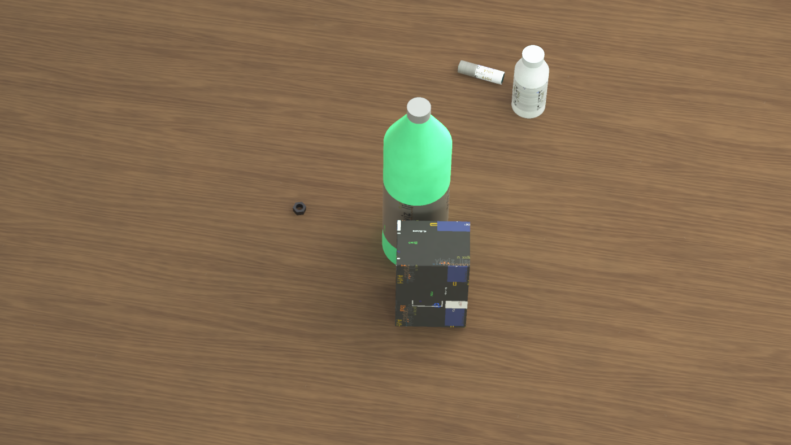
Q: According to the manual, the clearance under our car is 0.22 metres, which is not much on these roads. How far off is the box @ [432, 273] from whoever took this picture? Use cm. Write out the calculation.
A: True size: about 9.4 cm
Edge pixels: (396, 273), (469, 274)
Apparent size = sqrt((469 - 396)^2 + (274 - 273)^2) = 73 px
Focal length: about 2420 px
Depth = focal length * true size / apparent size = 2420 * 9.4 / 73 = 311.6 cm
